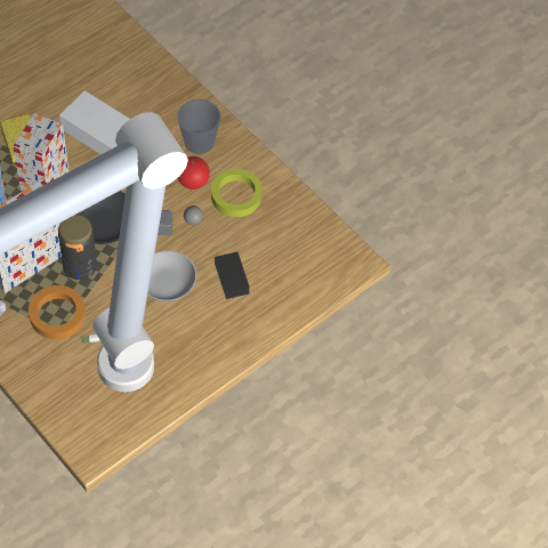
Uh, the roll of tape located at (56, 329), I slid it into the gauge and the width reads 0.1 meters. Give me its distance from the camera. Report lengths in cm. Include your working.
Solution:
True span = 10.0 cm (as stated)
Opposite edges: (29, 312), (85, 312)
Span in the image = 85 − 29 = 56 px
Focal length ≈ 1570 px
Distance = focal length × true span / span in the image = 1570 × 10.0 / 56 = 280.4 cm
